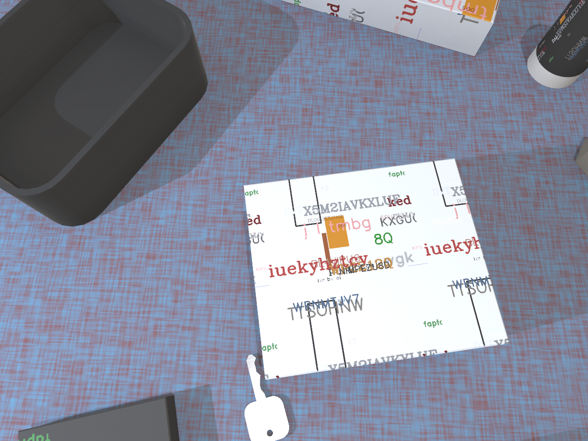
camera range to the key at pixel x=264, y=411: 28cm
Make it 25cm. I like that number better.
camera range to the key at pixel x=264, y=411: 28cm
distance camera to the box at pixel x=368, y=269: 24cm
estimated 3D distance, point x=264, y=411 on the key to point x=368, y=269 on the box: 12cm
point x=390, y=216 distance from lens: 25cm
